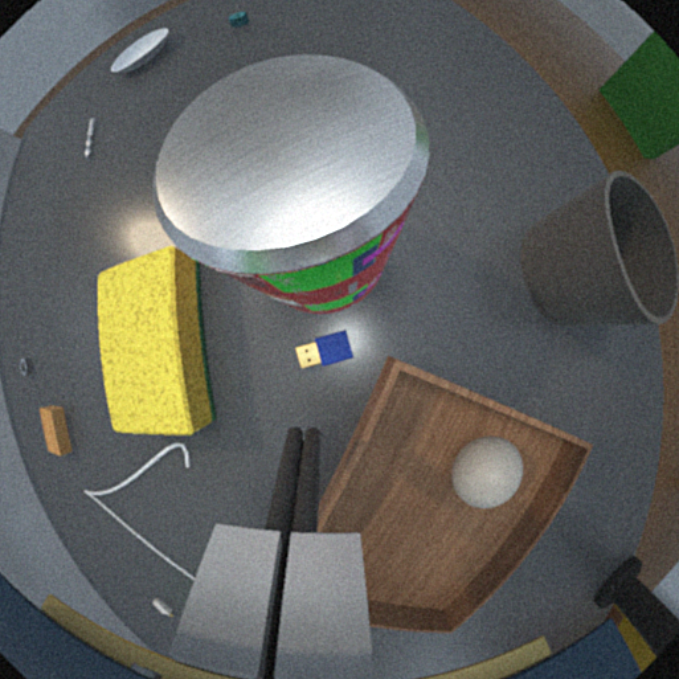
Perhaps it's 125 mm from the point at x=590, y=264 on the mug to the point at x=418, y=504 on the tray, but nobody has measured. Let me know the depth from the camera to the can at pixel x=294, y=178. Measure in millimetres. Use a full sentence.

Along the camera's viewing axis, the can at pixel x=294, y=178 is 51 mm out.

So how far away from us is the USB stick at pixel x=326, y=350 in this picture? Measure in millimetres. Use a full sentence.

Seen from the camera, the USB stick at pixel x=326, y=350 lies at a depth of 152 mm.

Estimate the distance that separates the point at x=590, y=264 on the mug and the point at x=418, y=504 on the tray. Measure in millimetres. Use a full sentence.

As the crow flies, the point at x=590, y=264 on the mug to the point at x=418, y=504 on the tray is 172 mm.

